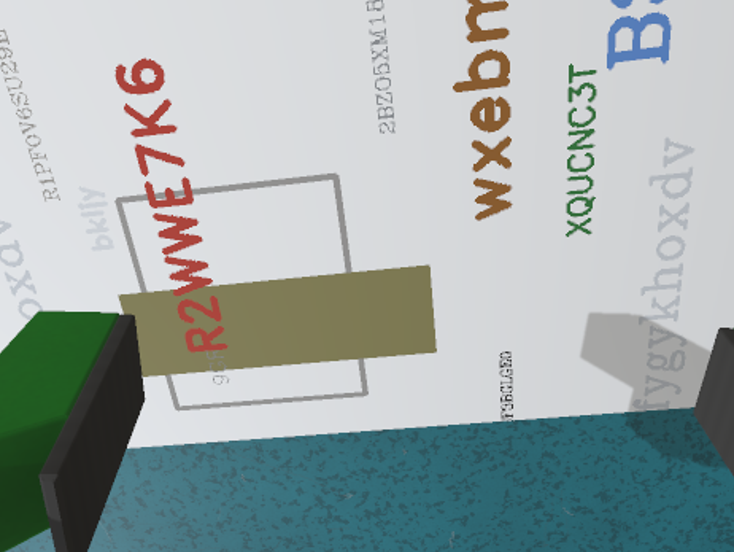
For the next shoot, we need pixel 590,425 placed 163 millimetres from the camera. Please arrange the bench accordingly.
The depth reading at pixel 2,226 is 181 millimetres.
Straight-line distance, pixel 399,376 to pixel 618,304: 56 millimetres.
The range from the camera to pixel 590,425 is 207 millimetres.
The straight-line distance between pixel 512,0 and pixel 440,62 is 18 millimetres.
